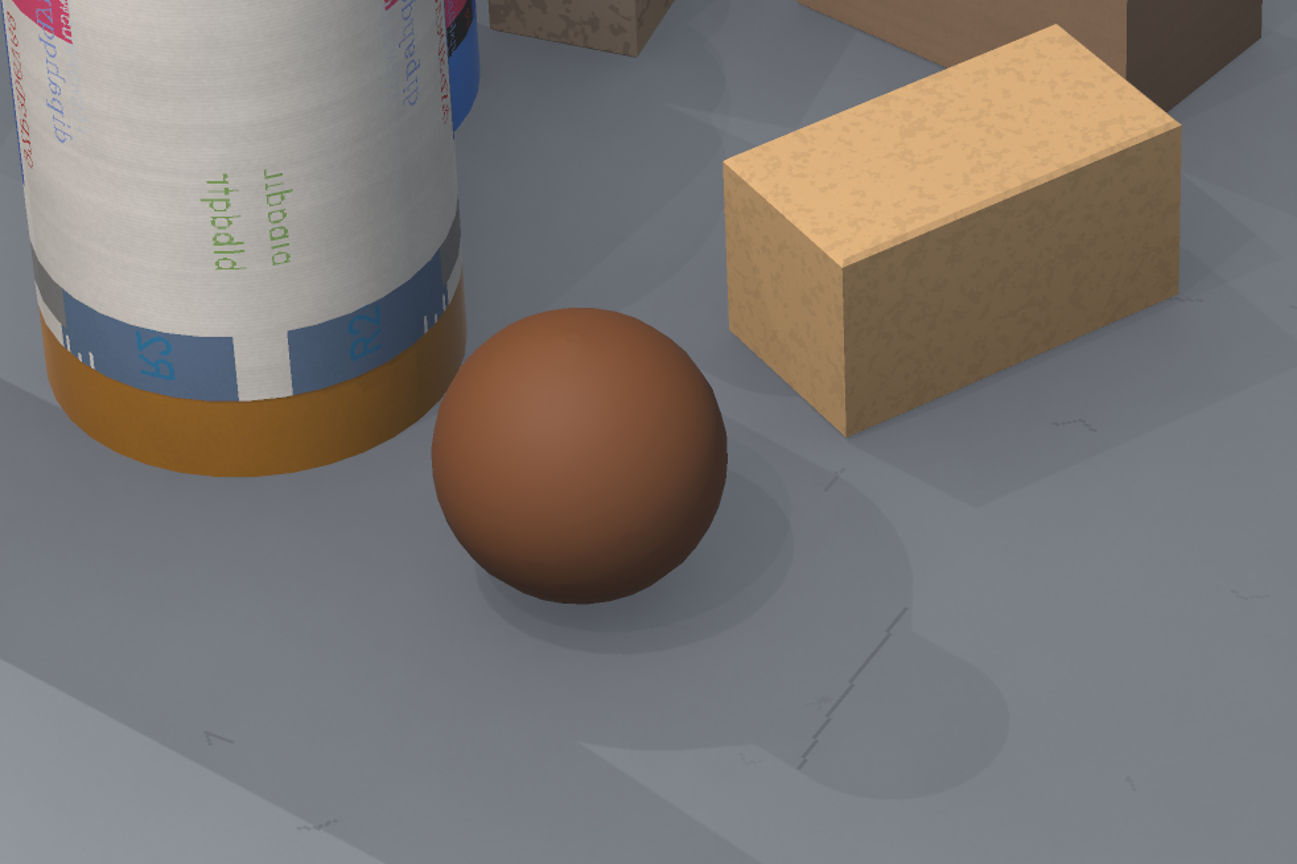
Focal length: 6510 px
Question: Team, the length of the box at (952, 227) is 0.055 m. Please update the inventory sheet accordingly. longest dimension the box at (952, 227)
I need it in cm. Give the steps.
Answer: Actual size ≈ 5.5 cm (as stated)
Answer: 5.5 cm
